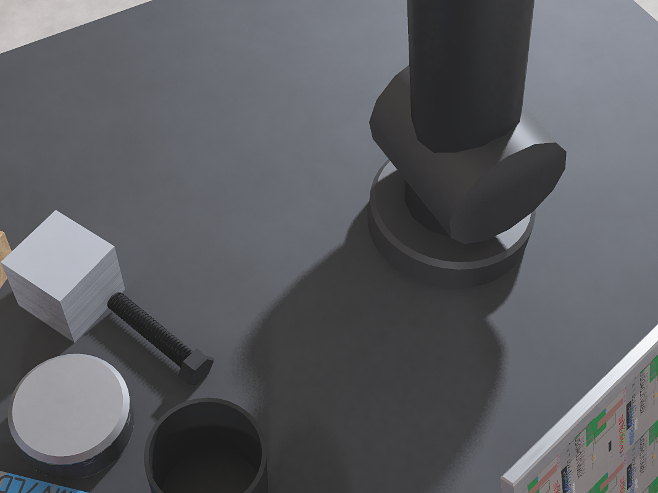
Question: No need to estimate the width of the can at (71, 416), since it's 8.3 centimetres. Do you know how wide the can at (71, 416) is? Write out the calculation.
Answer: Physical span ≈ 8.3 cm (your figure)
There's nothing to calculate: the width is 8.3 cm.
